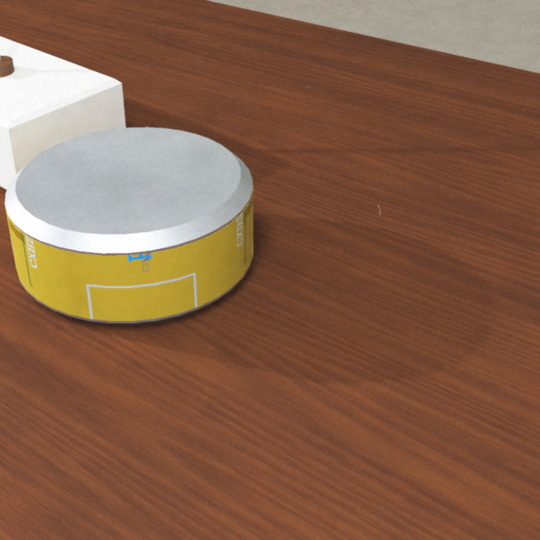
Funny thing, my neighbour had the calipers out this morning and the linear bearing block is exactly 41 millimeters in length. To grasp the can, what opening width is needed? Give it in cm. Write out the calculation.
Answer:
Depth ≈ 30.0 cm
Edge pixels: (9, 226), (253, 226)
Span in pixels = 253 - 9 = 244 px
Focal length ≈ 910 px
True span = depth * span in pixels / focal length = 30.0 * 244 / 910 = 8.0 cm
